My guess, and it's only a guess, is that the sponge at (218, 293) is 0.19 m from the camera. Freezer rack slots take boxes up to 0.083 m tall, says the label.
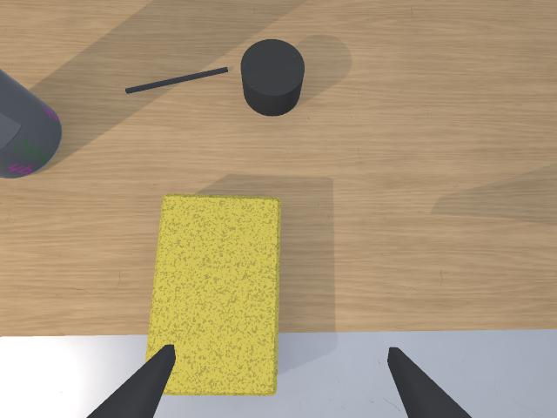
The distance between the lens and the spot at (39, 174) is 0.185 m.
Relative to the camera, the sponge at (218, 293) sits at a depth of 0.152 m.
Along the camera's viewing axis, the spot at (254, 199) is 0.162 m out.
